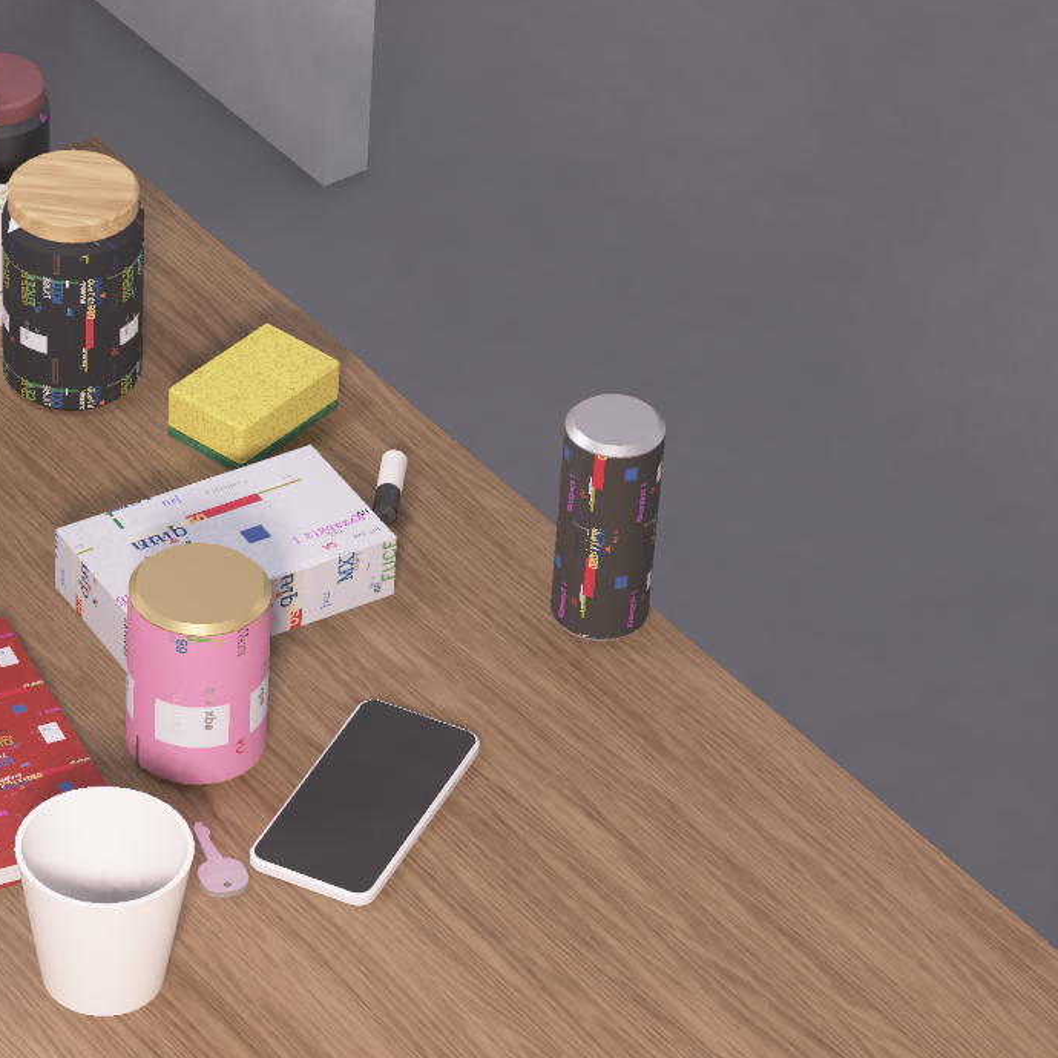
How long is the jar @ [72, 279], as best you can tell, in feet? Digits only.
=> 0.5
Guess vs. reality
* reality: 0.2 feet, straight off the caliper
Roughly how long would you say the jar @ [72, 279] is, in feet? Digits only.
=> 0.2
